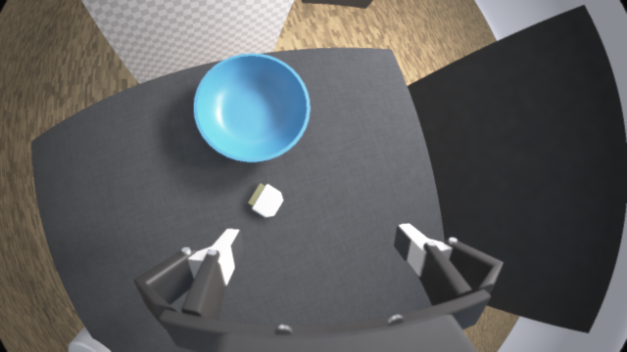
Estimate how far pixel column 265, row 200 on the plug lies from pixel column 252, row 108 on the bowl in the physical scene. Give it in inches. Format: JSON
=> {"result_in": 3.6}
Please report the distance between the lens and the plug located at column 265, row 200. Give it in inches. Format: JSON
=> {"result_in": 7.9}
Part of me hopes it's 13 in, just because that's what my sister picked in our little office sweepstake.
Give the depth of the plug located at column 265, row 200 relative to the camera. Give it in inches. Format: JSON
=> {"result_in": 7.9}
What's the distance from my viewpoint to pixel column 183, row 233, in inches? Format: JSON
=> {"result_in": 7}
